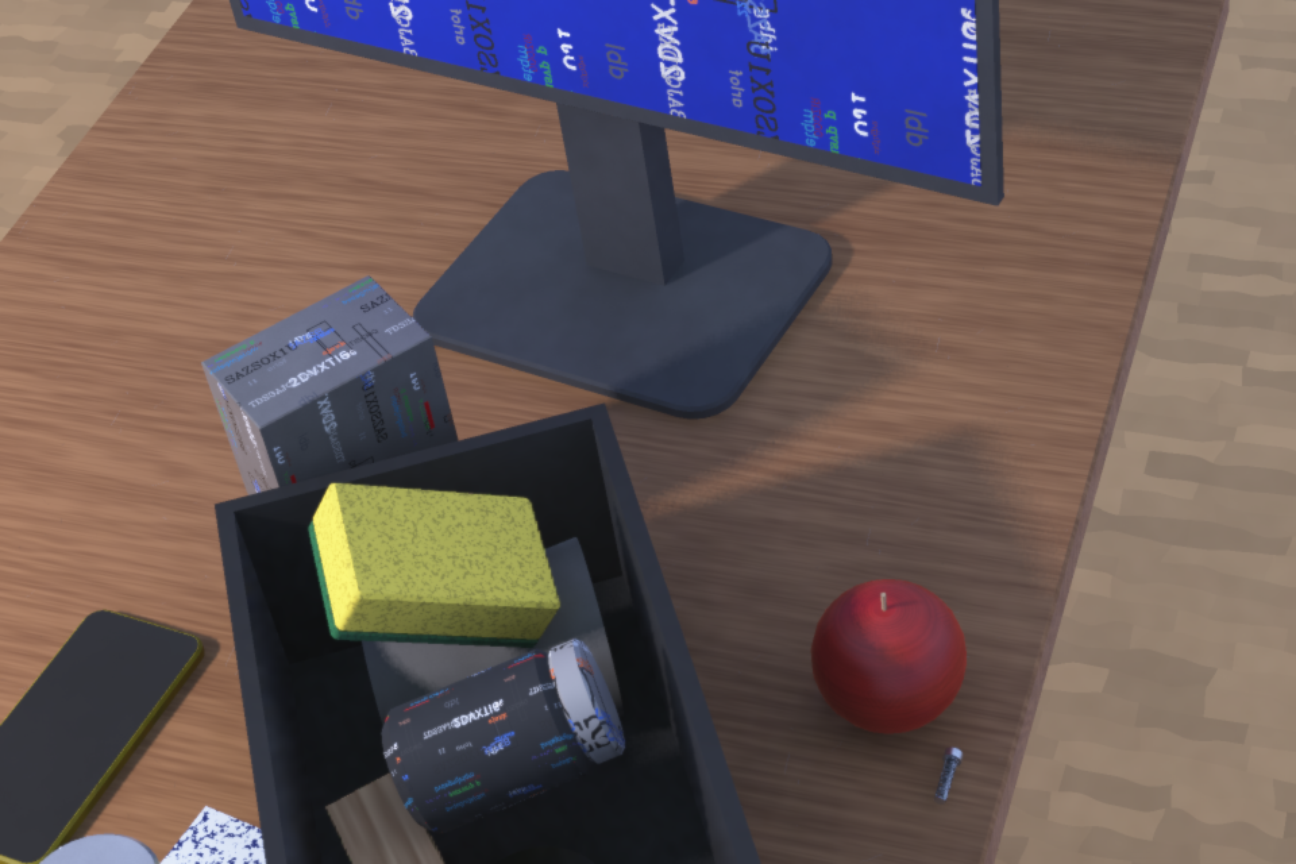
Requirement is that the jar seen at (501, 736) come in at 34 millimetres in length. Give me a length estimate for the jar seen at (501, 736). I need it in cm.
10.4 centimetres
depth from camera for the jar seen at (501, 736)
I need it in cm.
101.1 centimetres
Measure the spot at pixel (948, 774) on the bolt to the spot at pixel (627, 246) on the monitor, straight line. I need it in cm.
41.9 centimetres
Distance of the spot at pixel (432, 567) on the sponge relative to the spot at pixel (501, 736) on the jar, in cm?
9.2 centimetres
